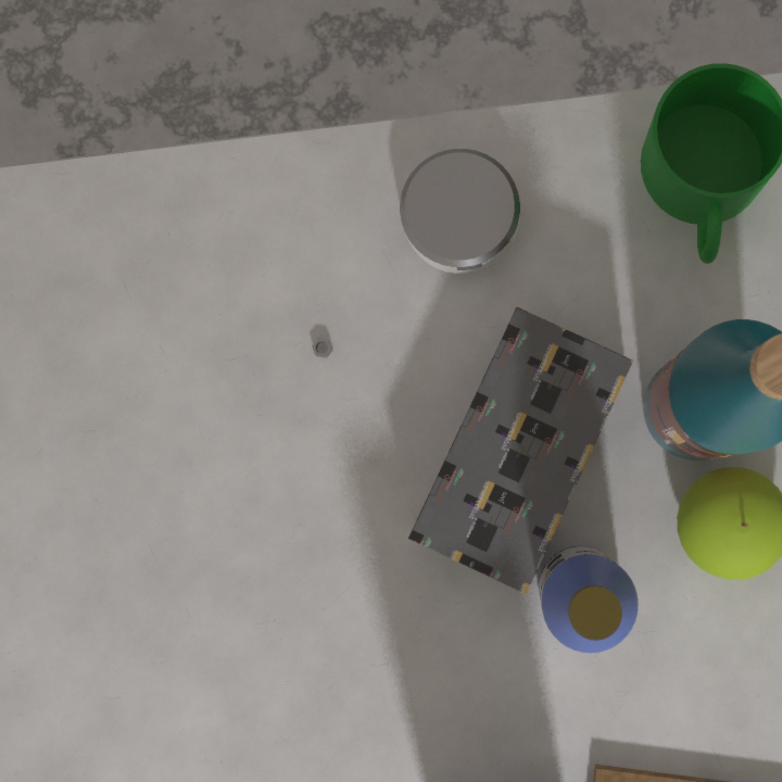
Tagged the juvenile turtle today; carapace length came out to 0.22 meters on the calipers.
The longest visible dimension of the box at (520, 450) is 0.17 meters.
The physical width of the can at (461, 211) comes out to 0.084 meters.
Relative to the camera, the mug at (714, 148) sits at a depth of 0.878 meters.
